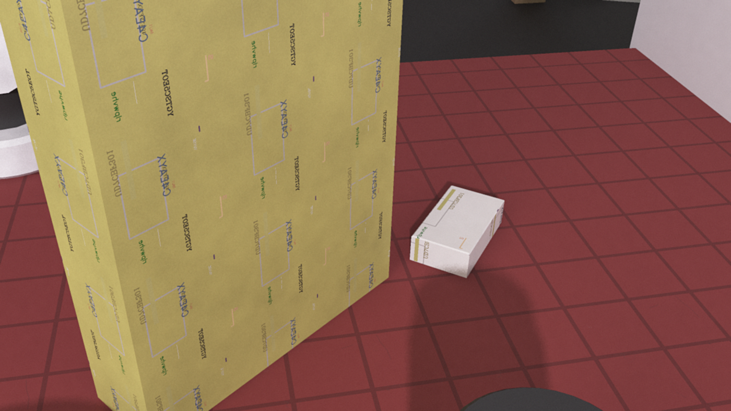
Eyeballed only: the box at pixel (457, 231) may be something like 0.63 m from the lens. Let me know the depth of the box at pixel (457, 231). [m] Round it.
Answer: 0.54
